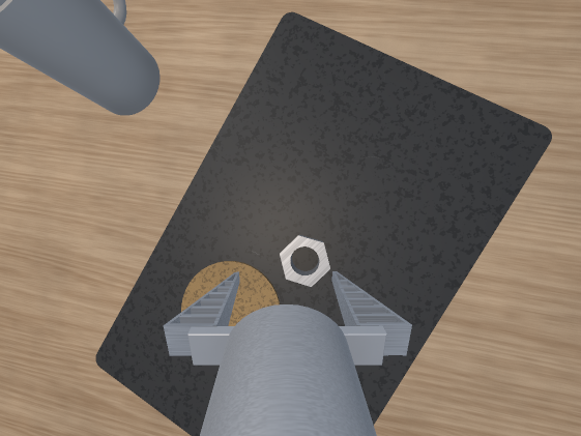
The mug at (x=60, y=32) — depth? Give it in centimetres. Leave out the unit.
15.2

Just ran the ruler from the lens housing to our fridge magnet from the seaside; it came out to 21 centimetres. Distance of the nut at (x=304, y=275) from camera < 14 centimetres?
No

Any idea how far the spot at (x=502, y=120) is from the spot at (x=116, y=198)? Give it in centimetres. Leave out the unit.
36.5

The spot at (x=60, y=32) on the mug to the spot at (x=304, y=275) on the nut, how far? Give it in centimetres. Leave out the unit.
24

